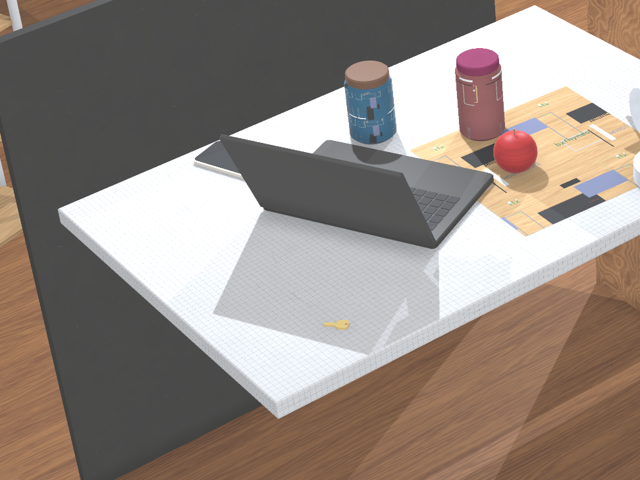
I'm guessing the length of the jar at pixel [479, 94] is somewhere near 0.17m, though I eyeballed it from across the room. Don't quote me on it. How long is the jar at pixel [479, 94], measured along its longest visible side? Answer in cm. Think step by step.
Distance ≈ 303.1 cm
Edges: (476, 48), (482, 140)
Size in pixels = √((482 − 476)² + (140 − 48)²) = 92 px
Focal length ≈ 1910 px
Real size = distance × size in pixels ÷ focal length = 303.1 × 92 ÷ 1910 = 14.6 cm
